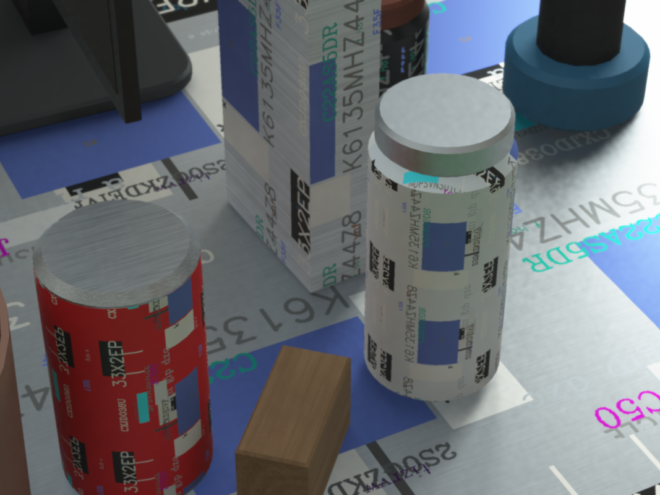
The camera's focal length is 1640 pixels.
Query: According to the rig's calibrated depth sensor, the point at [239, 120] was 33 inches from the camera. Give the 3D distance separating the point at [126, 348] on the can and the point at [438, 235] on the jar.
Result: 5.7 inches
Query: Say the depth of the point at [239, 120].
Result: 33 inches
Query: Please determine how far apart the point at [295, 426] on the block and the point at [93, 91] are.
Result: 13.1 inches
